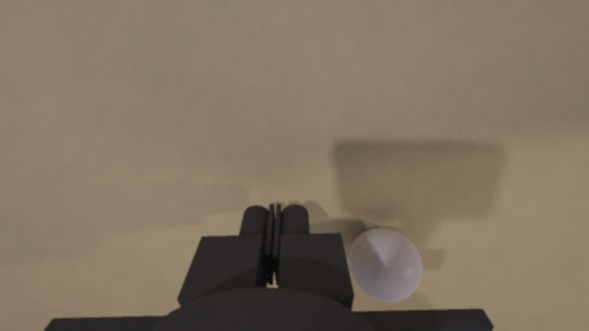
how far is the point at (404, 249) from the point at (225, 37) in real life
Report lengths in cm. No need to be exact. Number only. 13
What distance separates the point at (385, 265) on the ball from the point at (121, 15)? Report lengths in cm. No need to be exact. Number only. 16
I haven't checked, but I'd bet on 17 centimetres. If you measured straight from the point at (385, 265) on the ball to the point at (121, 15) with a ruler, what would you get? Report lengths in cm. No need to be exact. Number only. 16
